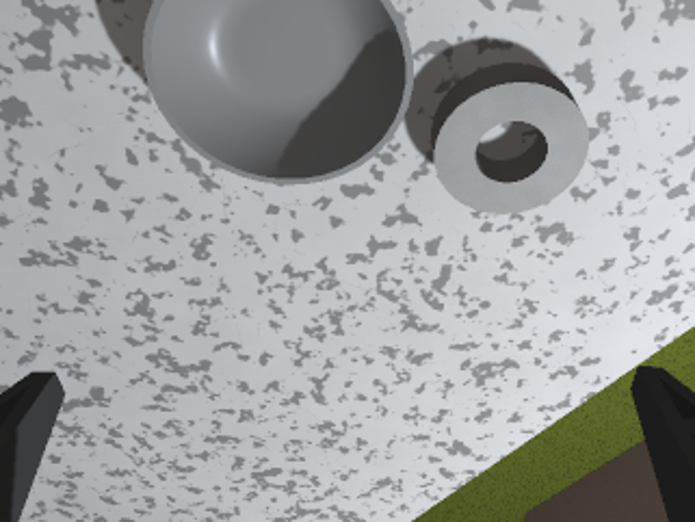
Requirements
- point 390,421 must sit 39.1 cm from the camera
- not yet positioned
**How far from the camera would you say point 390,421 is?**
About 44.2 cm

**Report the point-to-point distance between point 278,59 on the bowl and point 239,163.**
About 4.7 cm

